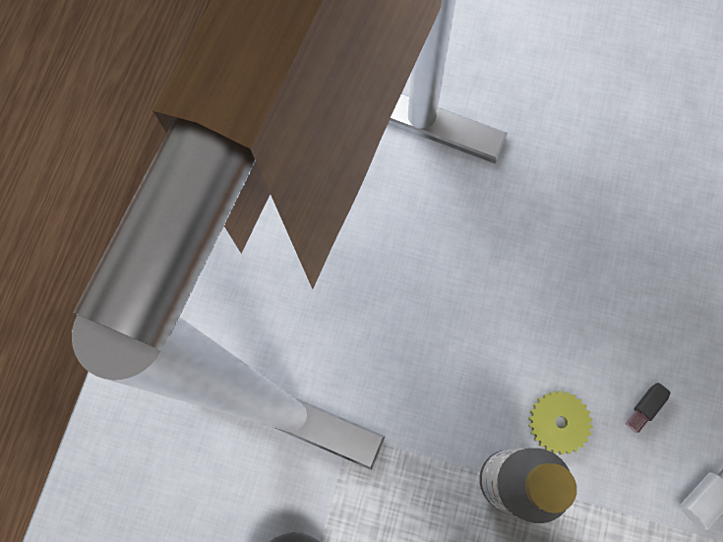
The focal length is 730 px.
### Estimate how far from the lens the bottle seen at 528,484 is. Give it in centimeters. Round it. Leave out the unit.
46

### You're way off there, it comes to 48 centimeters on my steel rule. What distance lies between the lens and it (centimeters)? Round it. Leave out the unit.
48

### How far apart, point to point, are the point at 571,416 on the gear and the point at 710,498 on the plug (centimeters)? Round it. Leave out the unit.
13

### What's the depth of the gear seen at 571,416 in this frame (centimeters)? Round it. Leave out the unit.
64

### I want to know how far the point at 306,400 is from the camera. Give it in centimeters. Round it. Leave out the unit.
66

